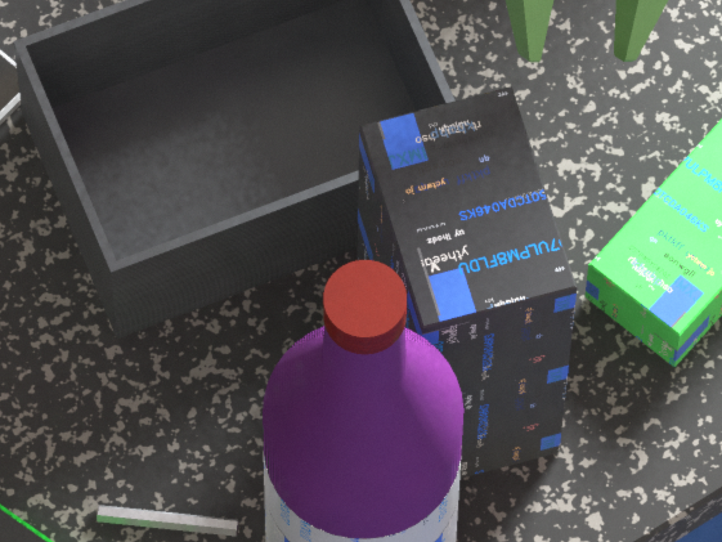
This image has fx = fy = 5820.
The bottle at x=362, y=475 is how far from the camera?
2.17 metres
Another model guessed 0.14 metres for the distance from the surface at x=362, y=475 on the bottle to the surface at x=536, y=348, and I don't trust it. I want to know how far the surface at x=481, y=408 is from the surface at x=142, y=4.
0.23 metres
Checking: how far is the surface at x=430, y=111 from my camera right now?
2.25 metres
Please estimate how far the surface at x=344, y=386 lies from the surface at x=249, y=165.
0.31 metres
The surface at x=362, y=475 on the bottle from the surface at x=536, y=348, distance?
0.13 metres
